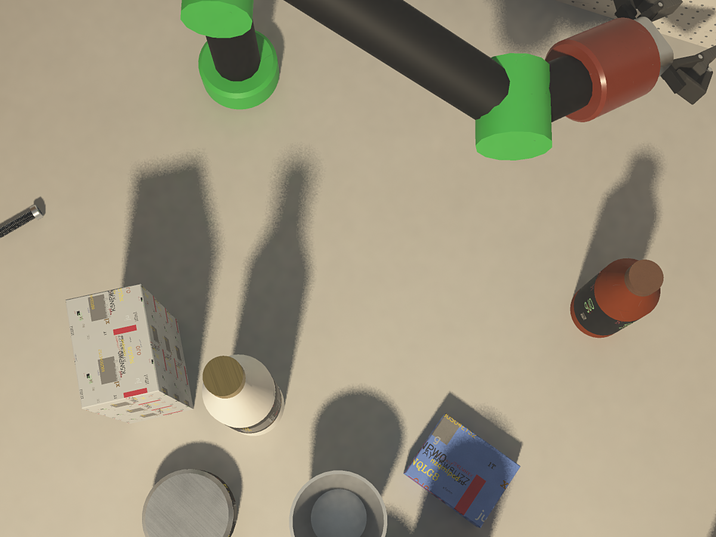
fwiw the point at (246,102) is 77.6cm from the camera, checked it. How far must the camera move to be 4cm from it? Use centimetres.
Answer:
73.6cm
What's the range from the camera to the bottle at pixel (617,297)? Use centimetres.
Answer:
65.2cm
